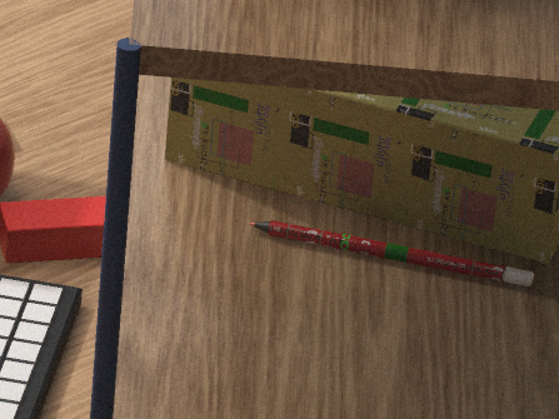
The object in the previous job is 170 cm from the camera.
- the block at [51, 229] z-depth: 266 cm.
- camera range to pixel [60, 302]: 261 cm.
